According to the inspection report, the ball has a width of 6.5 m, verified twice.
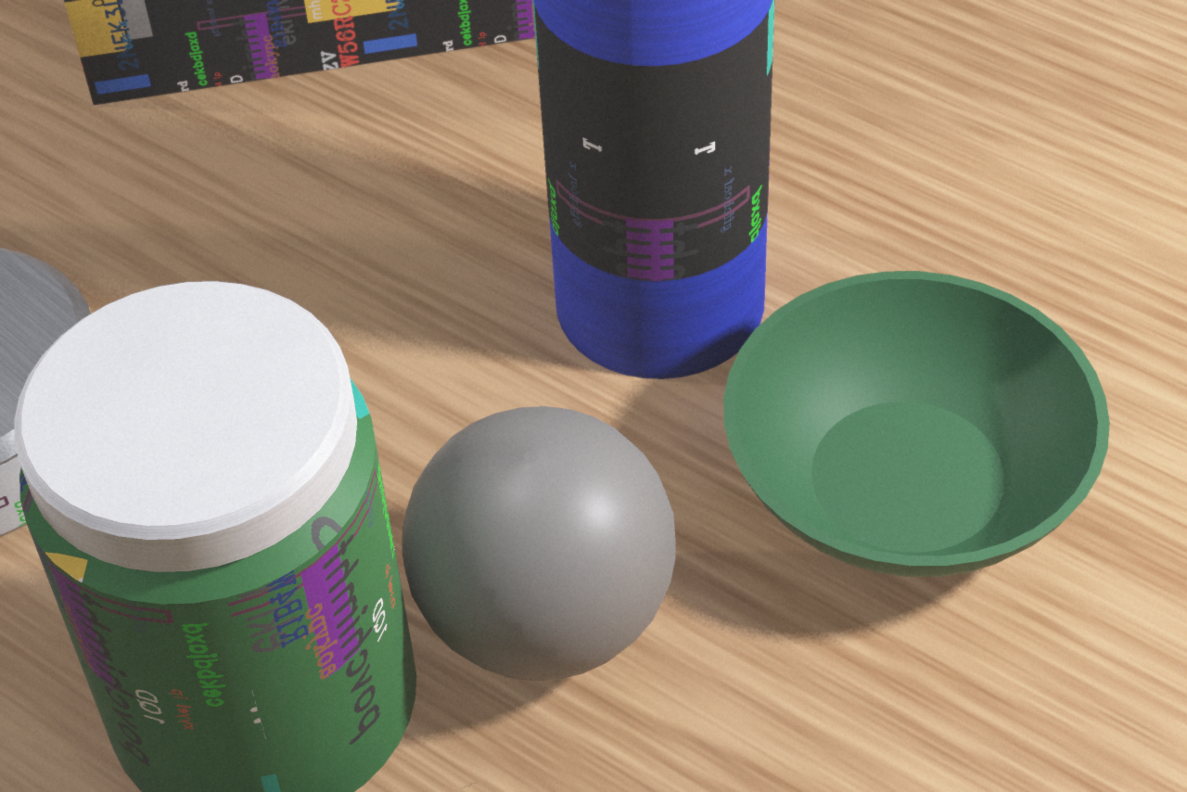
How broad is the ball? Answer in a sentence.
That 6.5 m doesn't fit this picture. I'd estimate 6.5 cm.
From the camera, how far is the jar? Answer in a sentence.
It's about 45 cm away.
